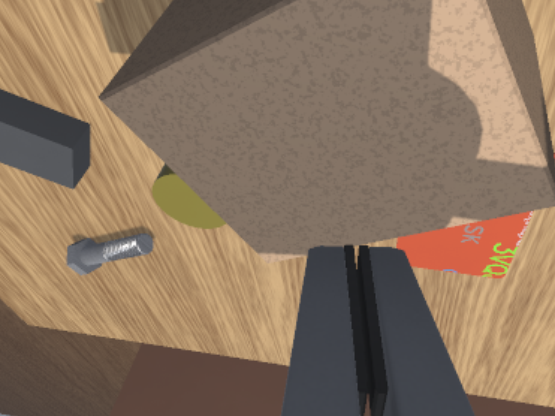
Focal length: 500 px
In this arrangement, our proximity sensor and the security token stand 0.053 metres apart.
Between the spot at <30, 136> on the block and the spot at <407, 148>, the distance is 0.177 metres.
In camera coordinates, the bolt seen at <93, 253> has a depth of 0.295 metres.
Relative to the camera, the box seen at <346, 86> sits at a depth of 0.095 metres.
